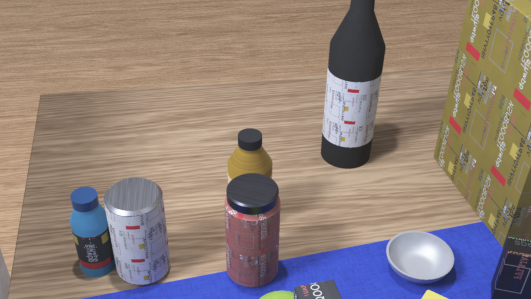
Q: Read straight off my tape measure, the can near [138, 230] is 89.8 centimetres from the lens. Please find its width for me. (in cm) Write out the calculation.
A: Depth ≈ 89.8 cm (from the question)
Opposite edges: (110, 234), (166, 228)
Size in the image = √((166 − 110)² + (234 − 228)²) = 56 px
Focal length ≈ 670 px
Real size = depth × size in the image / focal length = 89.8 × 56 / 670 = 7.5 cm
